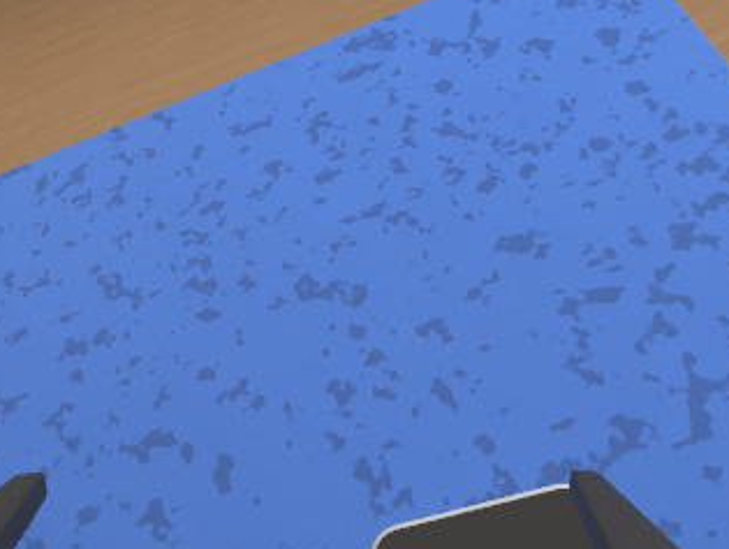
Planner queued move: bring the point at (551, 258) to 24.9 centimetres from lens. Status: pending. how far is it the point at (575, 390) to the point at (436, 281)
Approx. 6.6 centimetres
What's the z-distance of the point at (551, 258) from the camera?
Approx. 28.6 centimetres
